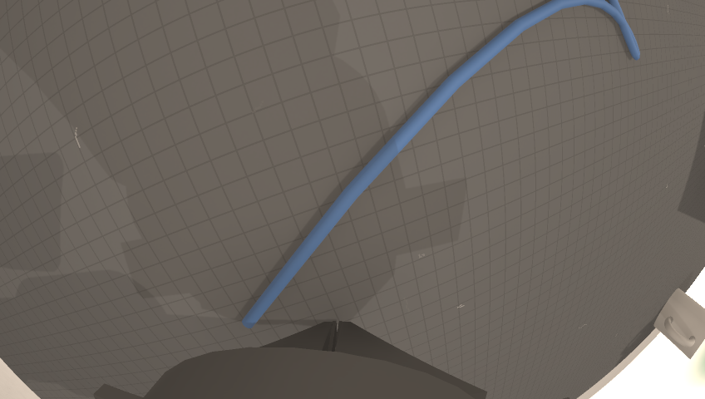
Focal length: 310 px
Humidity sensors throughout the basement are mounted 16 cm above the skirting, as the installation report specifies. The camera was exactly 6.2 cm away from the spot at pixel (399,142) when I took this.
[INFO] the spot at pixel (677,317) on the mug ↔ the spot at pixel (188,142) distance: 38.1 cm.
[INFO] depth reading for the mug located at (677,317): 16.3 cm.
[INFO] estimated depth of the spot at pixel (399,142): 6.2 cm.
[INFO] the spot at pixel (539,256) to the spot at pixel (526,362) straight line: 7.1 cm.
